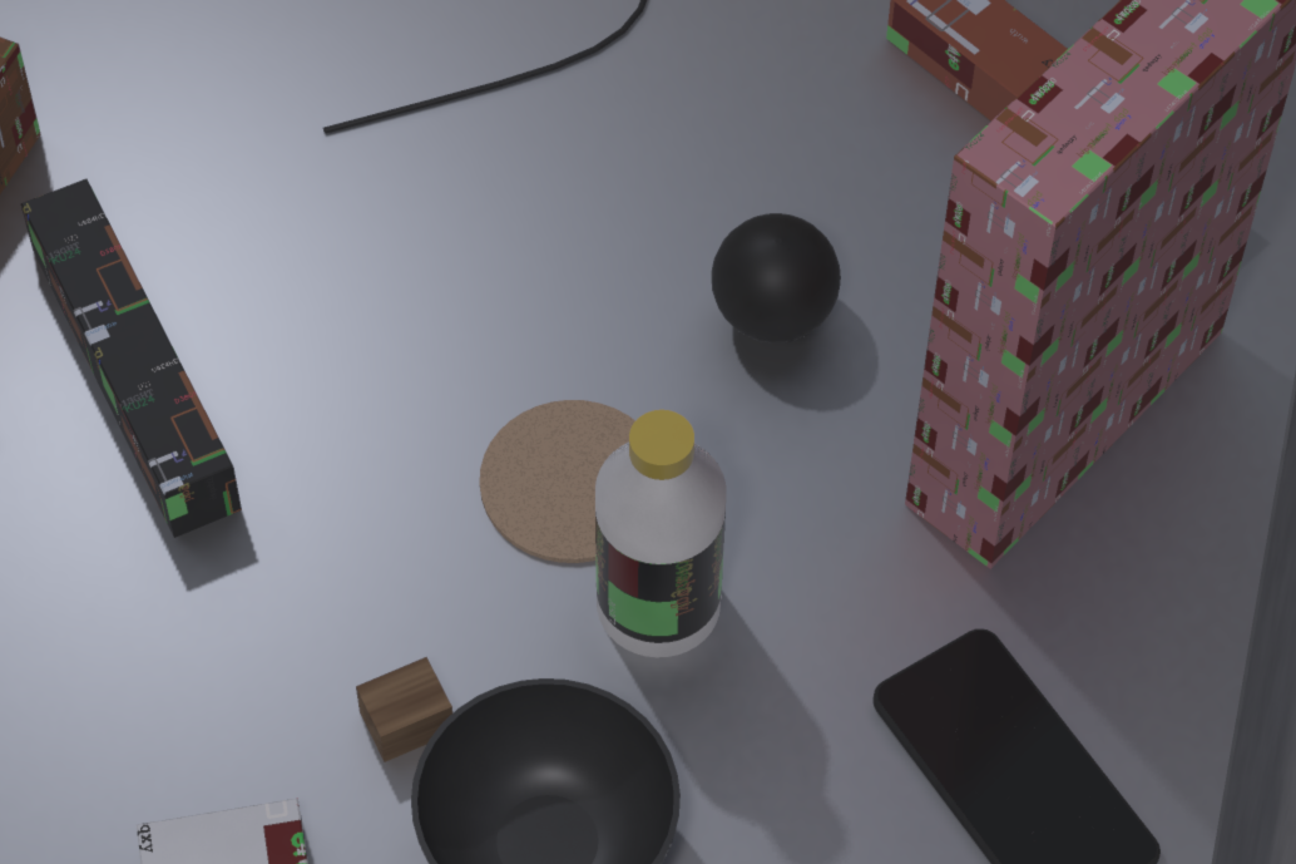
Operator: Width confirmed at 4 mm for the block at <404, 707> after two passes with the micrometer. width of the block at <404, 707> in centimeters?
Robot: Roughly 4 centimetres. The 4 mm figure must have the wrong number or unit.
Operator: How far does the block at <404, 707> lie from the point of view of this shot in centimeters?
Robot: About 160 centimetres
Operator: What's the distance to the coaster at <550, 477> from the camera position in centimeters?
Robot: About 169 centimetres
